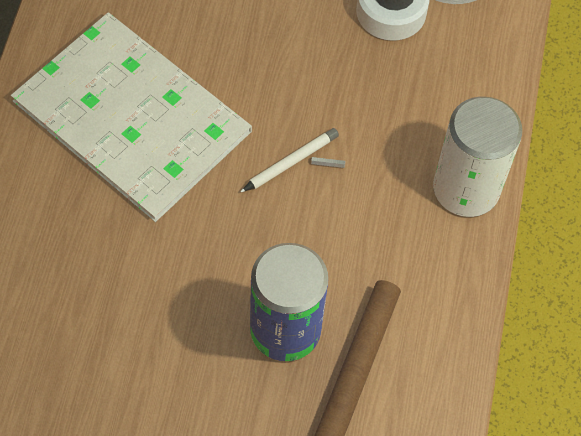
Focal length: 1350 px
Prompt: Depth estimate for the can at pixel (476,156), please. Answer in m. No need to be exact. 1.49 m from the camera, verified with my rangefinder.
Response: 1.49 m

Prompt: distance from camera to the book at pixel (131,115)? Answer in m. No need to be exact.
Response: 1.65 m

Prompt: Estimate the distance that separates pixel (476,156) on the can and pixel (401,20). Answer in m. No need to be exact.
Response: 0.28 m

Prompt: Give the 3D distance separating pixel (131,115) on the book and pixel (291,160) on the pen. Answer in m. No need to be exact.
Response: 0.21 m

